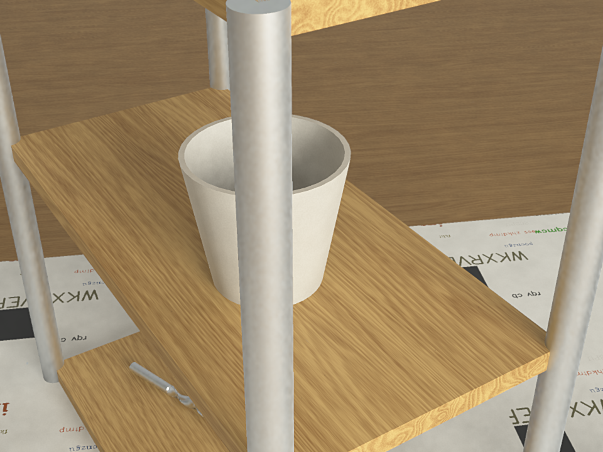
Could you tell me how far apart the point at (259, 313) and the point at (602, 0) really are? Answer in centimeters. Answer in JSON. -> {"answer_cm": 372.6}
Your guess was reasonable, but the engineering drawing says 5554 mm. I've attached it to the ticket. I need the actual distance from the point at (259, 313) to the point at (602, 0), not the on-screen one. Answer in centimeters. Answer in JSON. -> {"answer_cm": 555.4}
